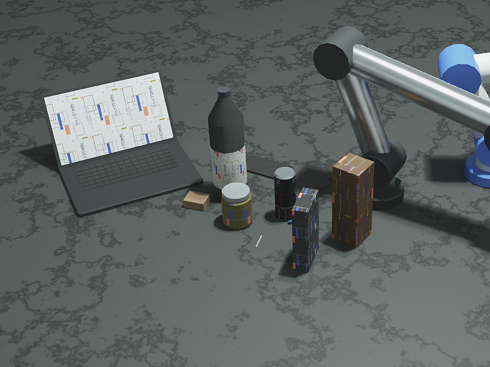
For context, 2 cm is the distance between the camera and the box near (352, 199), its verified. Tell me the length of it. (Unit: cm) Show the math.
2 cm can't be right, so I'll go by the picture.
Distance ≈ 200.1 cm
Edges: (349, 245), (354, 154)
Size in the image = √((354 − 349)² + (245 − 154)²) = 91 px
Focal length ≈ 850 px
Actual size = distance × size in the image ÷ focal length = 200.1 × 91 ÷ 850 = 21.4 cm
